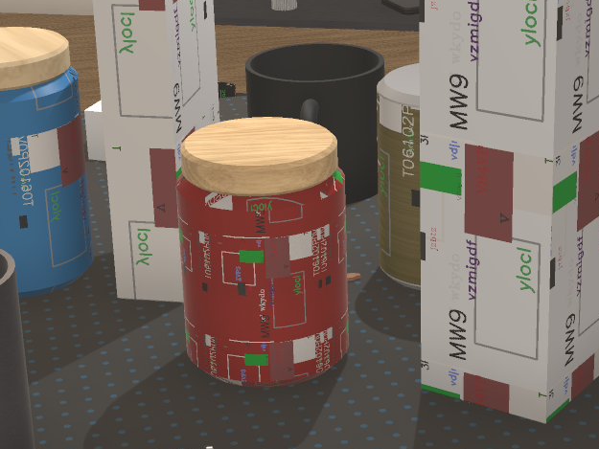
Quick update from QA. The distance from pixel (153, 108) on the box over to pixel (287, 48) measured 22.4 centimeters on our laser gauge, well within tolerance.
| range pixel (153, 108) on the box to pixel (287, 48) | 22.4 centimeters |
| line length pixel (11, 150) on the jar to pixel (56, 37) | 7.2 centimeters |
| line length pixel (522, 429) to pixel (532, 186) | 11.5 centimeters |
